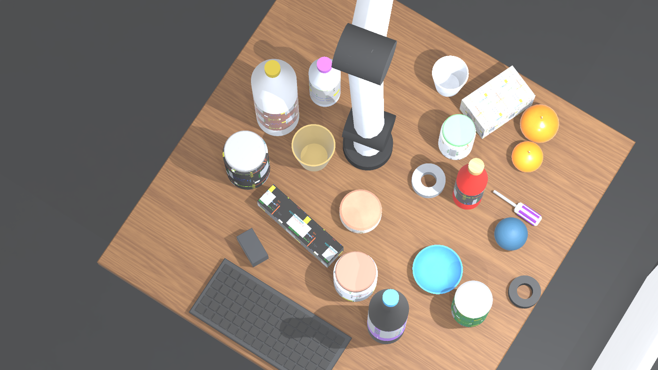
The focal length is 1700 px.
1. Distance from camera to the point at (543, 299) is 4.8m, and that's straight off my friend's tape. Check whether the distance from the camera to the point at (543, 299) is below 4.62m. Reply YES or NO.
NO
